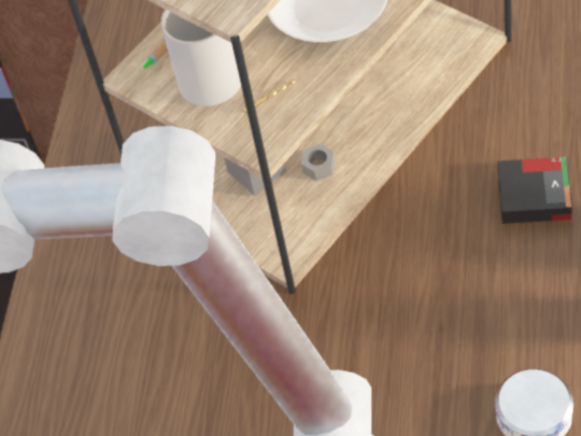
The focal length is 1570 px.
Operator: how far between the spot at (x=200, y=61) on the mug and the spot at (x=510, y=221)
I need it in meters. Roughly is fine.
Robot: ~0.5 m
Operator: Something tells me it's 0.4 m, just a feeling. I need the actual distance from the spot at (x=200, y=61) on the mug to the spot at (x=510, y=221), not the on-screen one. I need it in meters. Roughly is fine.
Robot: ~0.5 m
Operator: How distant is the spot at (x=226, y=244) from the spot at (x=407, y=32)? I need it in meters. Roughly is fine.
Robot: ~0.8 m
